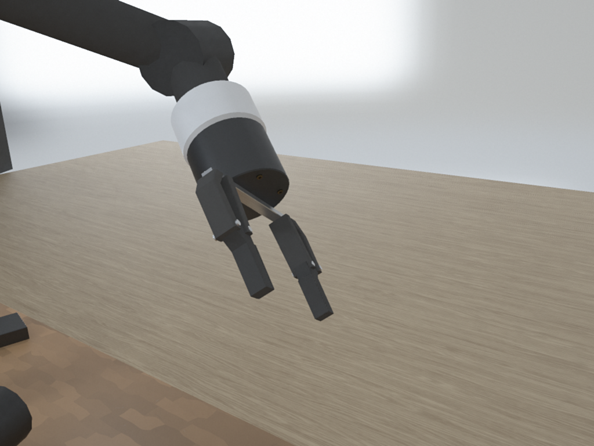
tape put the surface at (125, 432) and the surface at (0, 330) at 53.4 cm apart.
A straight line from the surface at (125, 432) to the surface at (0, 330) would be 53.4 cm long.
